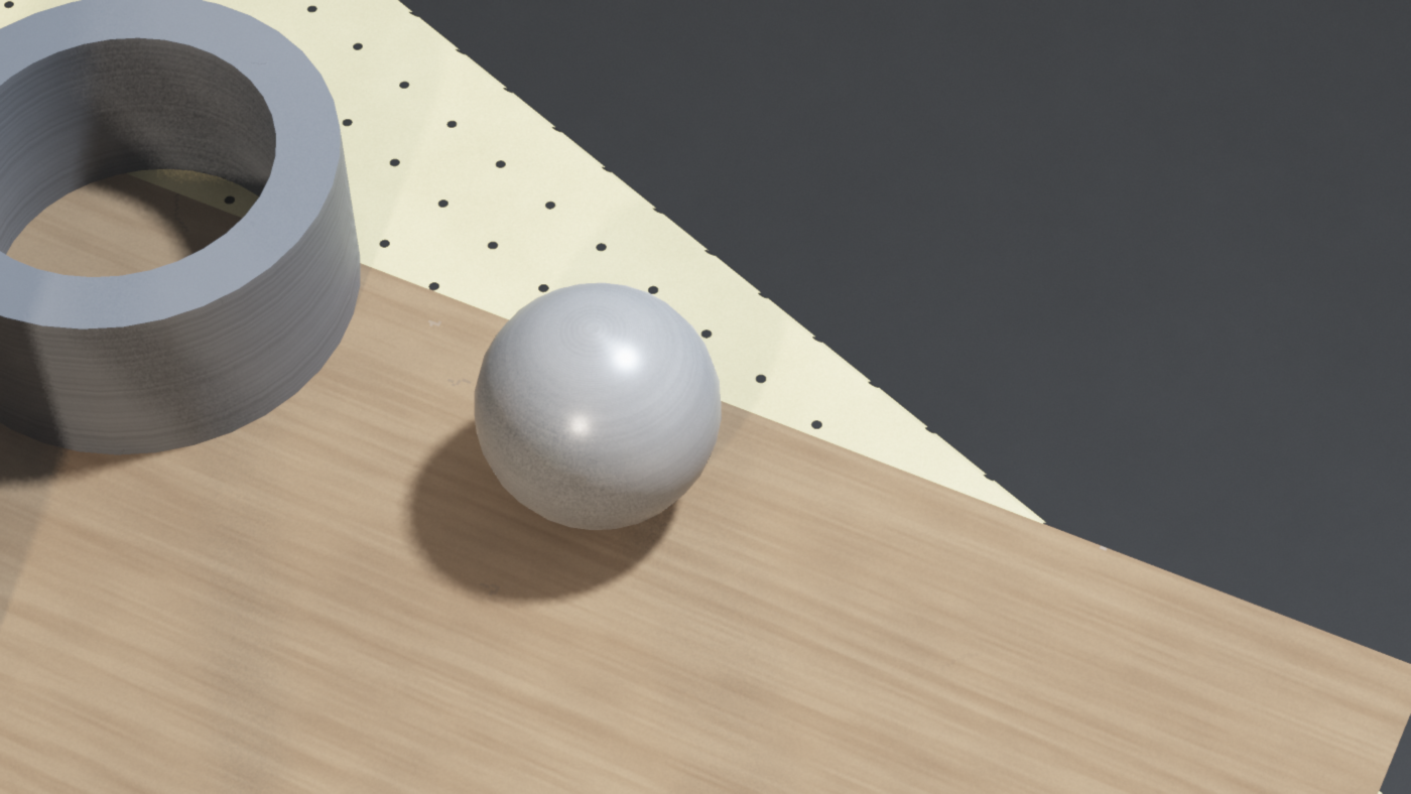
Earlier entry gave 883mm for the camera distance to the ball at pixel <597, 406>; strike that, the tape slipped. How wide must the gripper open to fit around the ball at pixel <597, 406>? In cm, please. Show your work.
Depth ~ 68.9 cm
Edges: (510, 318), (685, 493)
Size in pixels = sqrt((685 - 510)**2 + (493 - 318)**2) = 247 px
Focal length ~ 3050 px
Physical size = depth * size in pixels / focal length = 68.9 * 247 / 3050 = 5.6 cm
